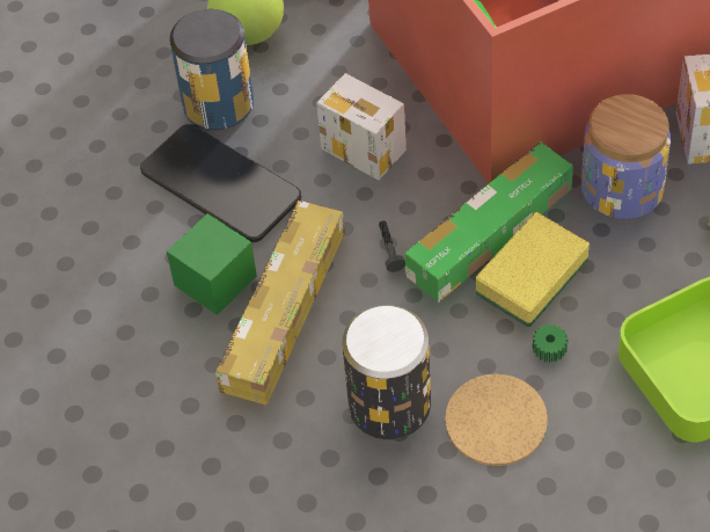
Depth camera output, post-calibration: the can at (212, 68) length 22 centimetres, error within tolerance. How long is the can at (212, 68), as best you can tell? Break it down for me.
Actual size ~ 22.0 cm (from the question)
Answer: 22.0 cm
